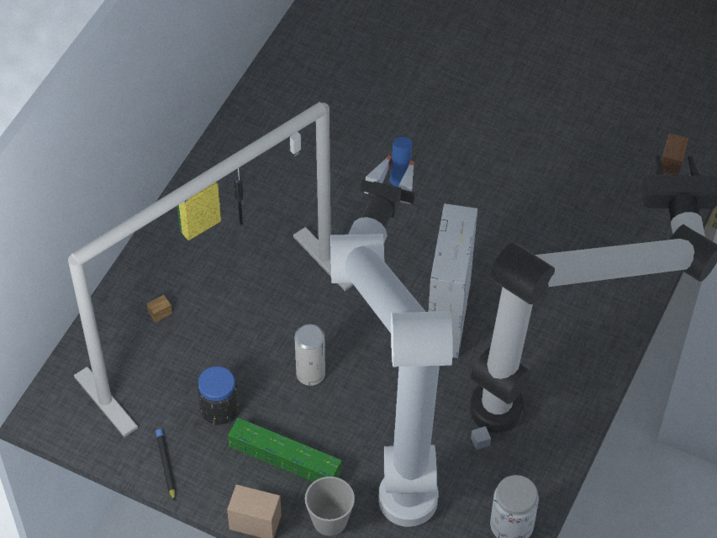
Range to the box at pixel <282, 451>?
It's about 11ft away.

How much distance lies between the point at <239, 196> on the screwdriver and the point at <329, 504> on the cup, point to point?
Somewhere around 2ft.

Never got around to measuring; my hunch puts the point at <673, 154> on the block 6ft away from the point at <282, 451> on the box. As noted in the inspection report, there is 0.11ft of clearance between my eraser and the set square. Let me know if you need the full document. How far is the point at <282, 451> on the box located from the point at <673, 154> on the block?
The distance is about 3ft.

